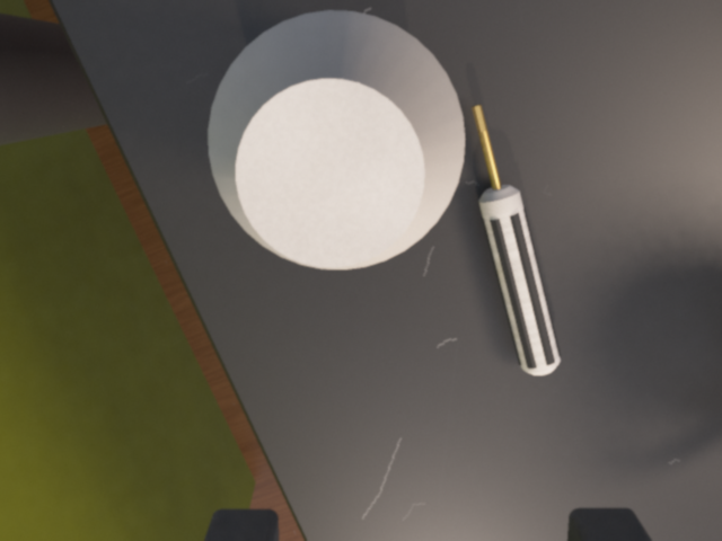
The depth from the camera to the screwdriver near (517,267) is 28.9 cm.
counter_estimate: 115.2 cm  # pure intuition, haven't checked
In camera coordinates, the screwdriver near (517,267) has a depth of 28.9 cm.
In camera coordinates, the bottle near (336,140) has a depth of 11.7 cm.
